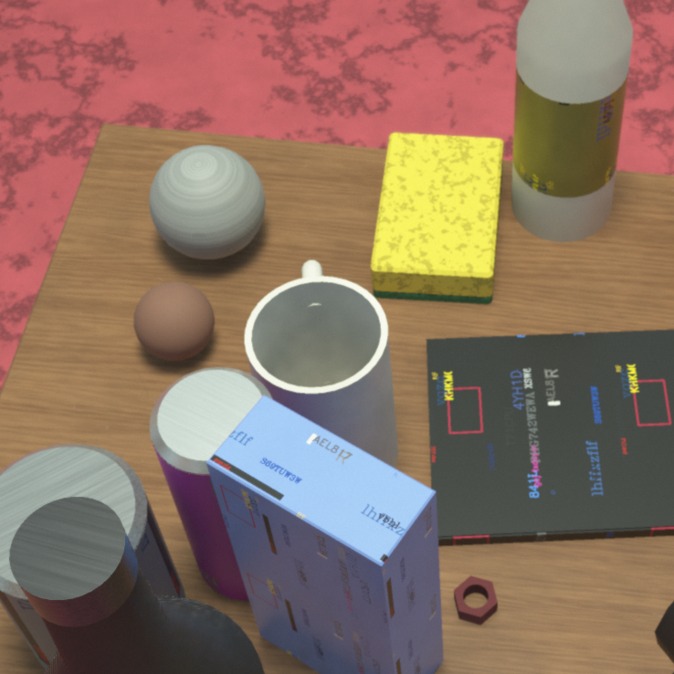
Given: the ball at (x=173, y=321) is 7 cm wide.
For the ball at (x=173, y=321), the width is 7 cm.
